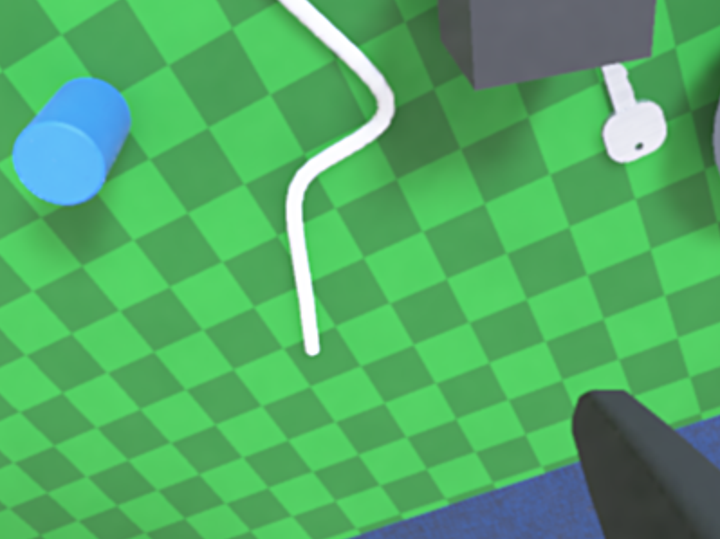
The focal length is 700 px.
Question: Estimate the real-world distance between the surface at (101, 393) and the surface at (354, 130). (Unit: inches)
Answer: Estimated: 8.2 in.

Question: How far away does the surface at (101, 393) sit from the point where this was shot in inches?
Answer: 15 in, roughly.

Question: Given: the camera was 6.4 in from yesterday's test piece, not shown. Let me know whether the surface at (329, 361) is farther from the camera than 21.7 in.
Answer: nope

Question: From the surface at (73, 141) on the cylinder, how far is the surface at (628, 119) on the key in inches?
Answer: They're about 9.1 in apart.

